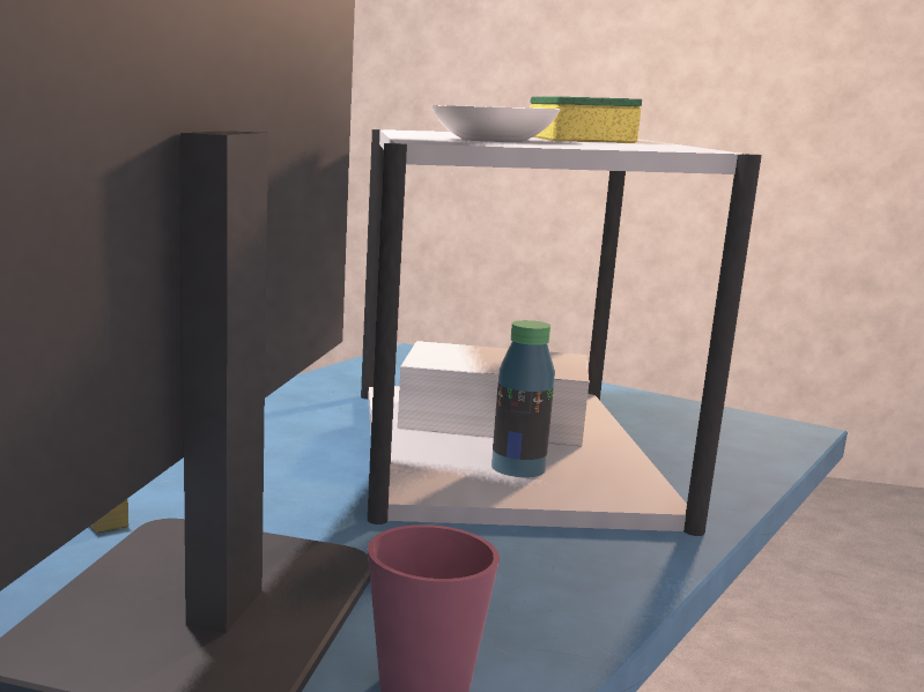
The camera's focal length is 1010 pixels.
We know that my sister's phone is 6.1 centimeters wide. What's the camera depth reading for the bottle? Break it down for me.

True size ≈ 4.2 cm
Edges: (497, 396), (552, 401)
Apparent size = √((552 - 497)² + (401 - 396)²) = 55 px
Depth = focal length × true size / apparent size = 1010 × 4.2 / 55 = 77.1 cm
